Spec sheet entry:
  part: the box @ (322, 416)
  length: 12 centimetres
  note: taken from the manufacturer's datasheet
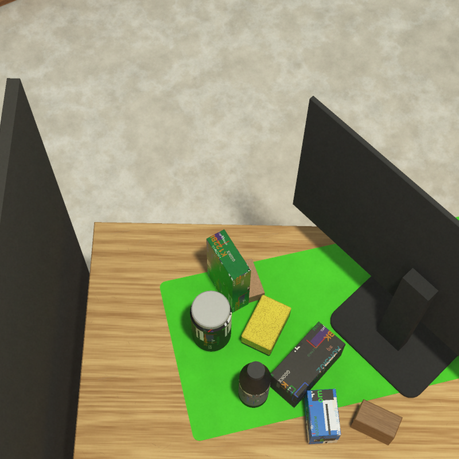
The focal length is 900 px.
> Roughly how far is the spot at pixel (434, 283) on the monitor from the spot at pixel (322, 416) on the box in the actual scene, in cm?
approx. 41 centimetres
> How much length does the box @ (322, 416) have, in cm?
12 centimetres
